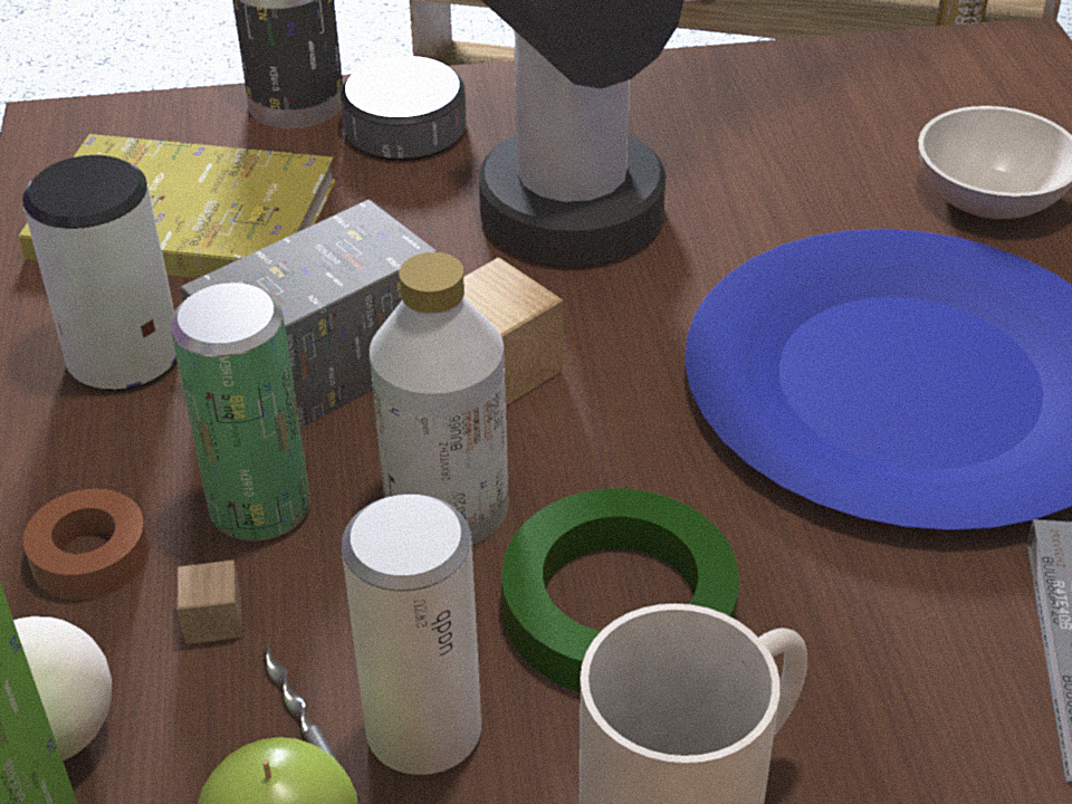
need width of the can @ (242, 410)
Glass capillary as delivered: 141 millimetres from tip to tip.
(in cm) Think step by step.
Depth ~ 79.4 cm
Edges: (190, 422), (295, 401)
Span in the image = sqrt((295 - 190)**2 + (422 - 401)**2) = 107 px
Focal length ~ 1630 px
Real span = depth * span in the image / focal length = 79.4 * 107 / 1630 = 5.2 cm
